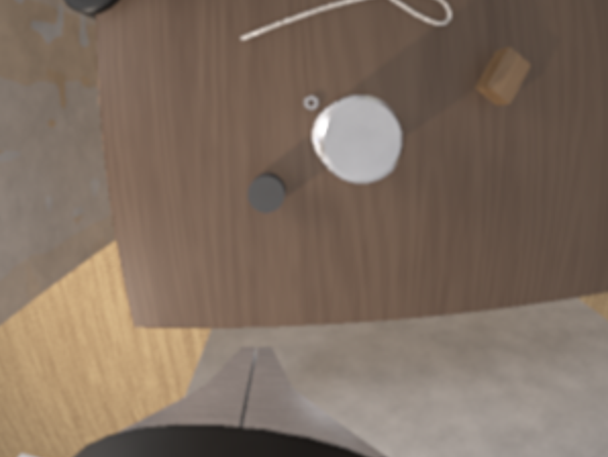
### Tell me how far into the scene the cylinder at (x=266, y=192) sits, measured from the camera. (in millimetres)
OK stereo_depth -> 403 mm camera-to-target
403 mm

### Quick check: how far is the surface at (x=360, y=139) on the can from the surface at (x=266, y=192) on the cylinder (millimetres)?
About 127 mm

